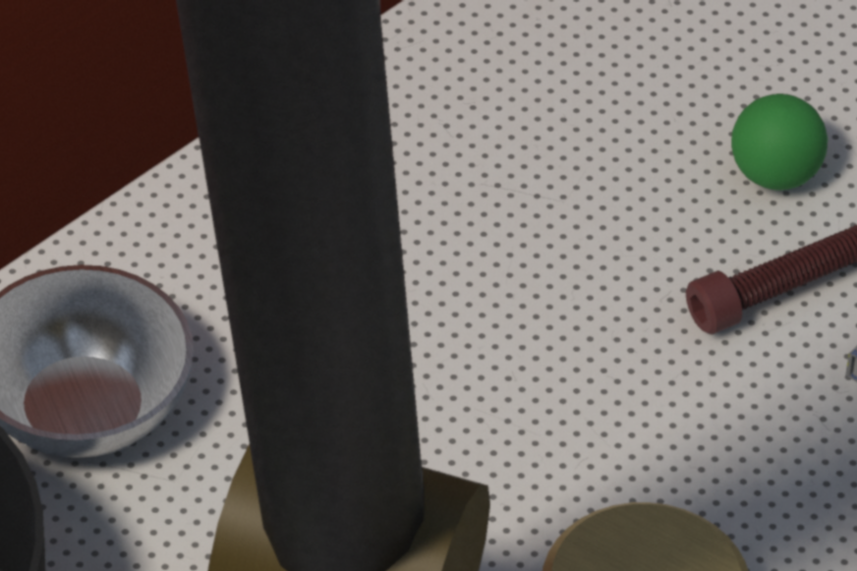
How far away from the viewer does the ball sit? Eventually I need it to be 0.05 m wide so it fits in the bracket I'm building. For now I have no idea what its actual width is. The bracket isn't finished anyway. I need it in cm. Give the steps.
Physical span ≈ 4.2 cm
Opposite edges: (731, 142), (827, 142)
Span in the image = 827 - 731 = 96 px
Focal length ≈ 4180 px
Depth = focal length * physical span / span in the image = 4180 * 4.2 / 96 = 182.9 cm
